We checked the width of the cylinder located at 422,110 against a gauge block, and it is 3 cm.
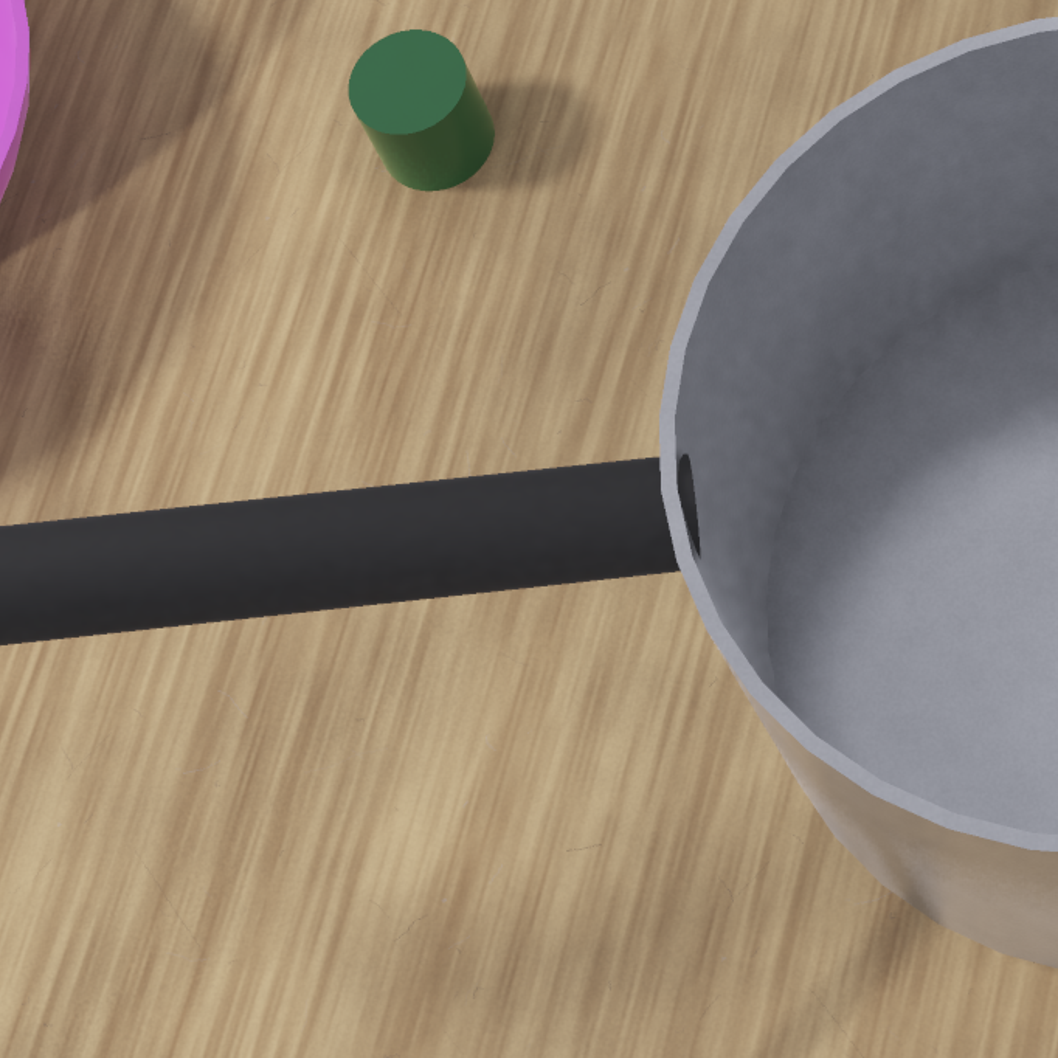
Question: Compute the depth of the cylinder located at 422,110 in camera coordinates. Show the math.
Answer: True size = 3.0 cm (from the question)
Endpoints: (368, 137), (475, 84)
Size in the image = √((475 - 368)² + (137 - 84)²) = 119 px
Focal length ≈ 2990 px
Distance from the camera = focal length · true size / size in the image = 2990 · 3.0 / 119 = 75.4 cm
